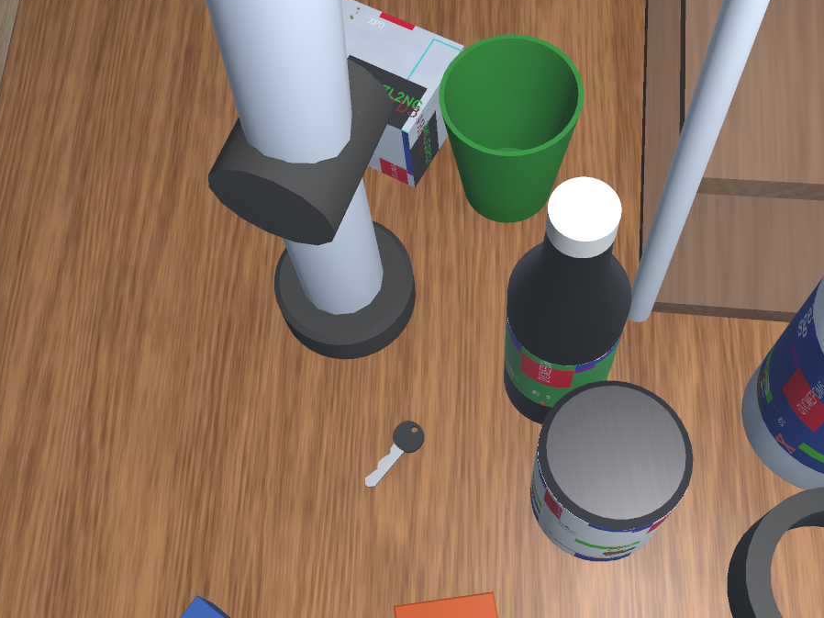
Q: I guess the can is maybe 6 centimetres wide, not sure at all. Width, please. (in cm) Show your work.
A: Depth: about 52.2 cm
Edge pixels: (544, 420), (665, 517)
Size in pixels = sqrt((665 - 544)^2 + (517 - 420)^2) = 155 px
Focal length: about 1070 px
Actual size = depth * size in pixels / focal length = 52.2 * 155 / 1070 = 7.6 cm
